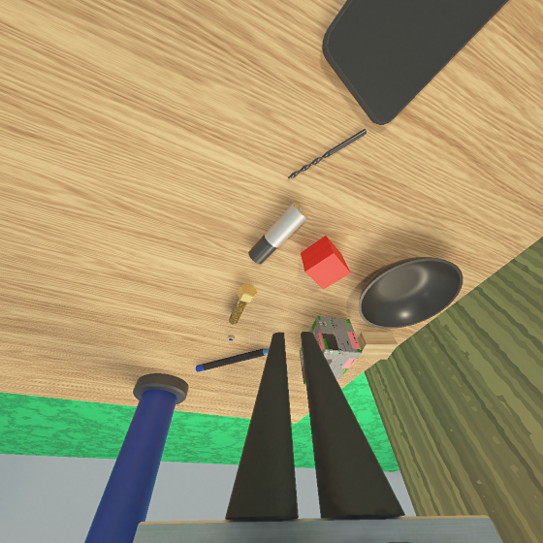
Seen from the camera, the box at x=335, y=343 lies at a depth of 0.27 metres.
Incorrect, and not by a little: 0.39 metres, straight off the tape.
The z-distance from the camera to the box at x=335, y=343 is 0.39 metres.
